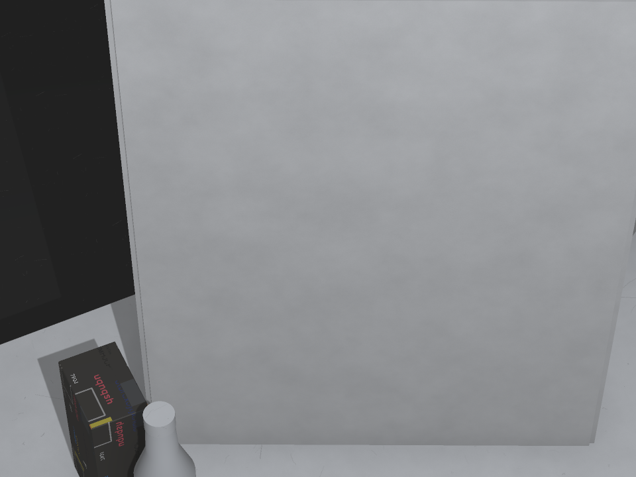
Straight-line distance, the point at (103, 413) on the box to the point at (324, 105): 0.4 metres.
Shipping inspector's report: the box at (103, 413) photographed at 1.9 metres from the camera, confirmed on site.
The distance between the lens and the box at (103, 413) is 1.9 metres.
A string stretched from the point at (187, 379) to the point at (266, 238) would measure 0.24 metres.
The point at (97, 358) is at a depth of 1.95 metres.
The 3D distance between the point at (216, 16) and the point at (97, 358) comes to 0.46 metres.
